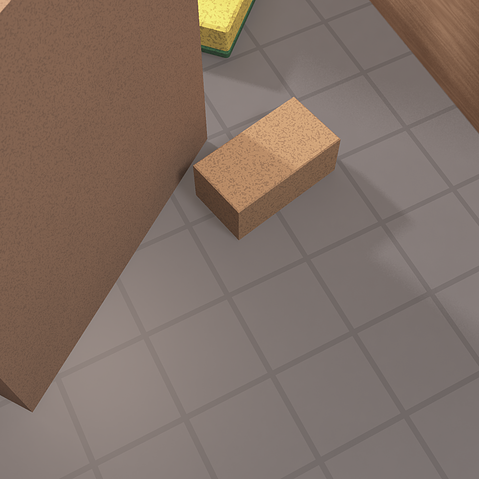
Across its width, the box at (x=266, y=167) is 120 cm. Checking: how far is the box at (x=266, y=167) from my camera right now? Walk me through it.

120 cm can't be right, so I'll go by the picture.
Real size ≈ 5.2 cm
Endpoints: (242, 132), (292, 200)
Size in the image = sqrt((292 - 242)^2 + (200 - 132)^2) = 84 px
Focal length ≈ 740 px
Depth = focal length * real size / size in the image = 740 * 5.2 / 84 = 45.8 cm
